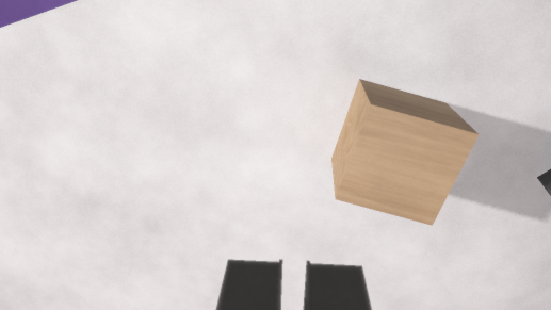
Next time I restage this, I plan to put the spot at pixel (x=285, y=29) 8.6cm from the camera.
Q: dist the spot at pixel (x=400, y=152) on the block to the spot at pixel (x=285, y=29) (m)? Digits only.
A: 0.092
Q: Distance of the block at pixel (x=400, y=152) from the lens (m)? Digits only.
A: 0.191
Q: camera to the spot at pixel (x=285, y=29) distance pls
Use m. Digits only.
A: 0.223
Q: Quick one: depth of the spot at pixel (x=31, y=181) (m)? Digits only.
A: 0.277
